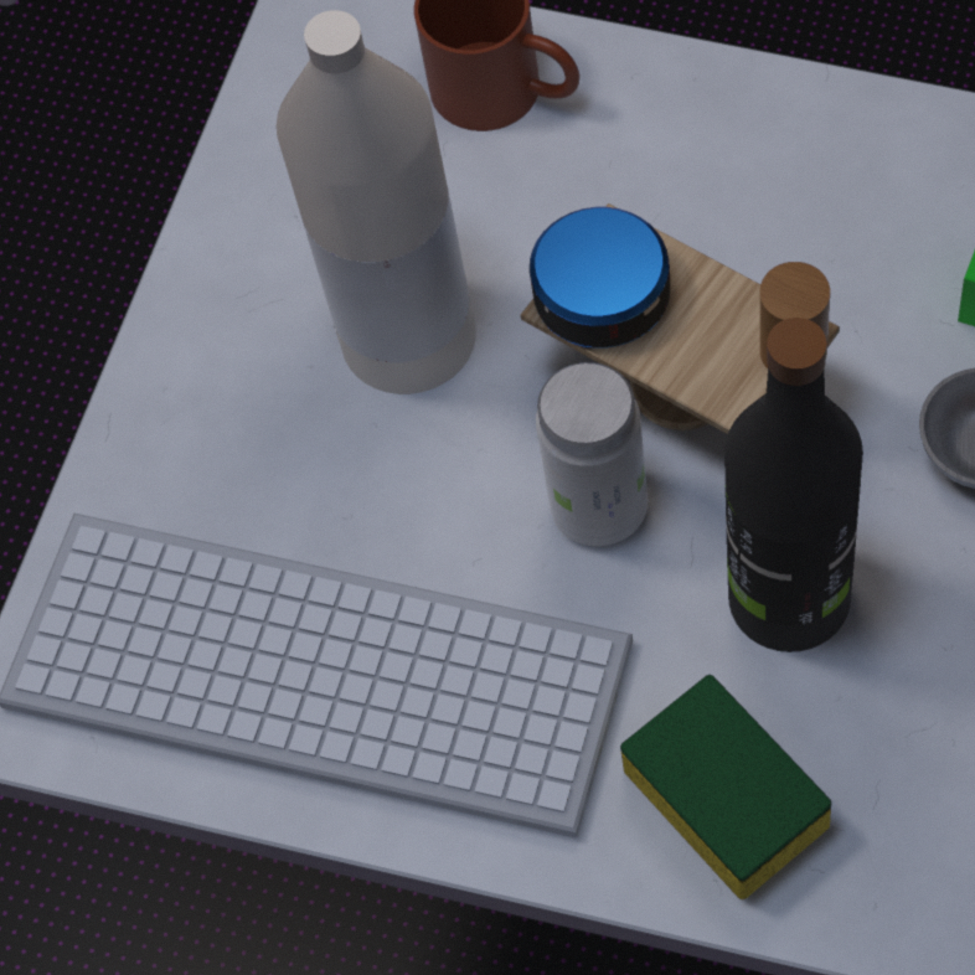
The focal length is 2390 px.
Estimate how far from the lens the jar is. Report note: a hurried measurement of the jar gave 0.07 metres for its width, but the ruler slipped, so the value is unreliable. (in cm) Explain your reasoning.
Actual size ≈ 5.9 cm
Endpoints: (541, 458), (642, 449)
Size in pixels = √((642 - 541)² + (458 - 449)²) = 101 px
Depth = focal length · actual size / size in pixels = 2390 · 5.9 / 101 = 139.6 cm
